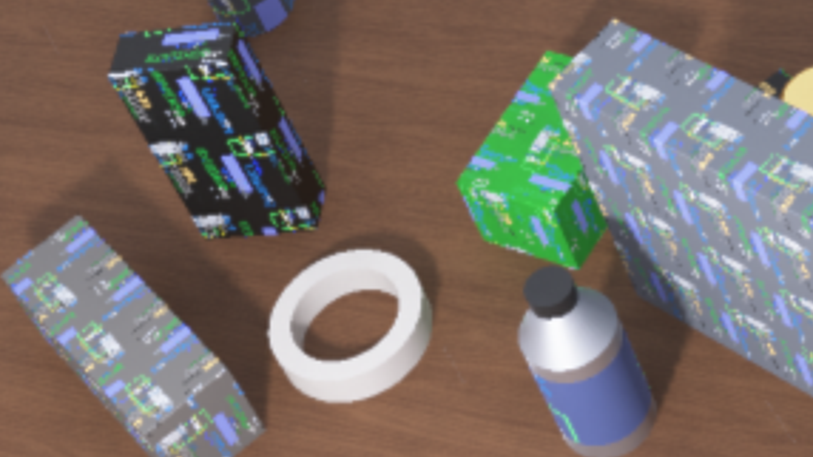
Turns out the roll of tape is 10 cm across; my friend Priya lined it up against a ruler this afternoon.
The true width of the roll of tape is 10 cm.
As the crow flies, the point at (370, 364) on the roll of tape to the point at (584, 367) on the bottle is 19 cm.
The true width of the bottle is 6 cm.
